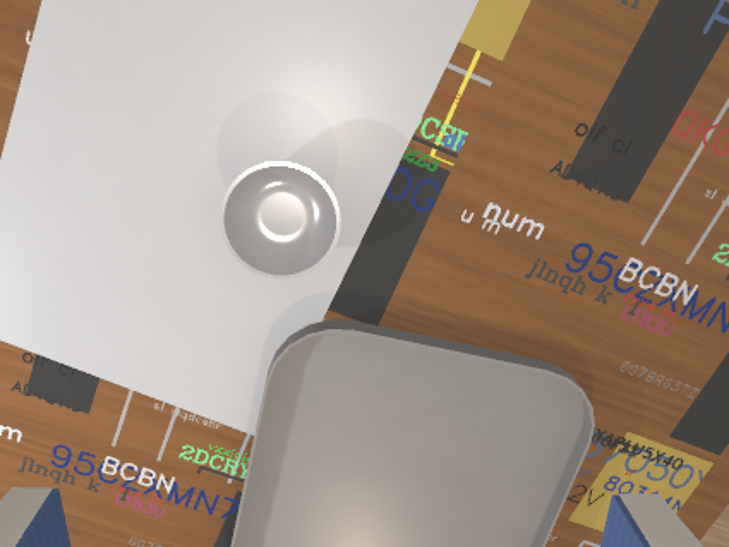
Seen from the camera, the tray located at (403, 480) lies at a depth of 49.7 cm.
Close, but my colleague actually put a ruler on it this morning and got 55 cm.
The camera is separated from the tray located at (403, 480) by 55 cm.
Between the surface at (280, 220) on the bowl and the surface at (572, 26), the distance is 25.4 cm.
